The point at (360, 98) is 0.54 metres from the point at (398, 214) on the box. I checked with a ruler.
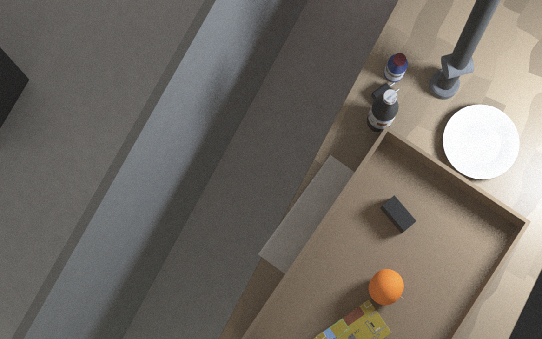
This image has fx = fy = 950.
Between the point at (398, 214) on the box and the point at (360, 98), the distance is 0.54 metres.
